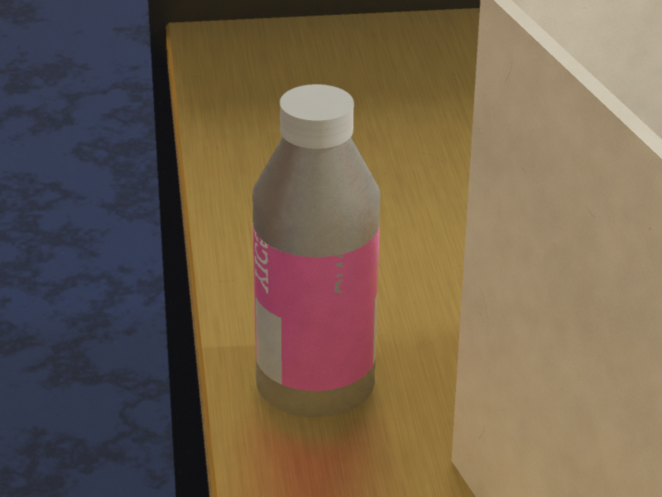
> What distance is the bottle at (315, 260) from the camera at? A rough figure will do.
Around 70cm
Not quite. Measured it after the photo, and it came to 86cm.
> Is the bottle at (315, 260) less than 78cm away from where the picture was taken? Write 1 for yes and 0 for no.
0
